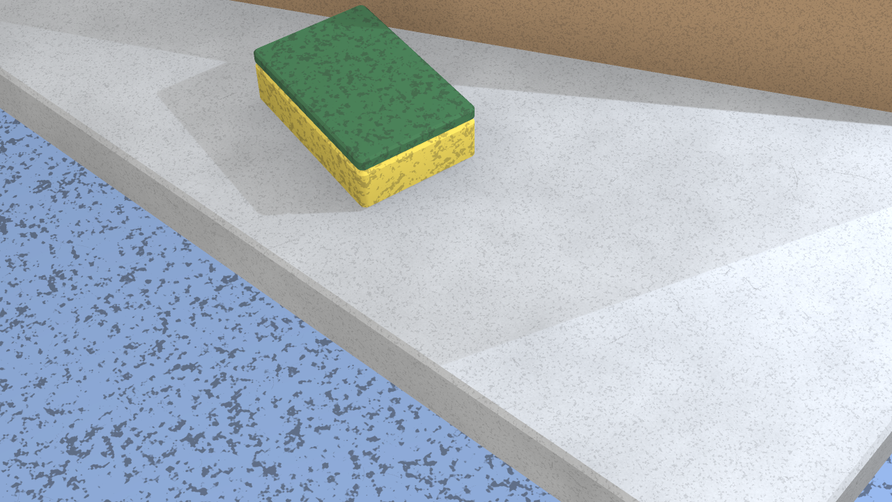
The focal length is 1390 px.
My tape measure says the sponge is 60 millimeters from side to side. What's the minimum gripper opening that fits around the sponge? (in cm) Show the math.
True size ≈ 6.0 cm, as given
Answer: 6.0 cm
